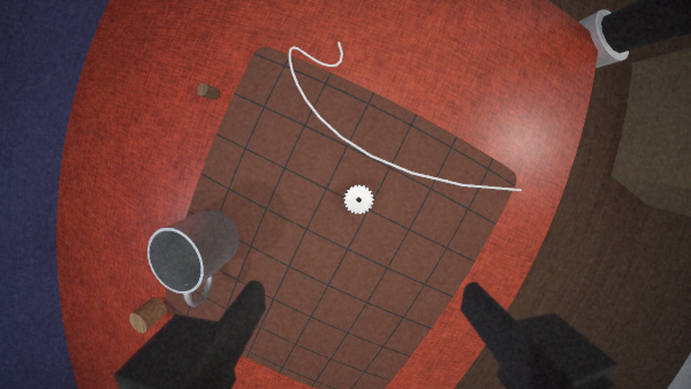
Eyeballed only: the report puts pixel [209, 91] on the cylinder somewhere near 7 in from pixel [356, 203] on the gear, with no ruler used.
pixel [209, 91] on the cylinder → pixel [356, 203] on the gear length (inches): 8.9
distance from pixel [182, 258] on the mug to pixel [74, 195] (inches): 12
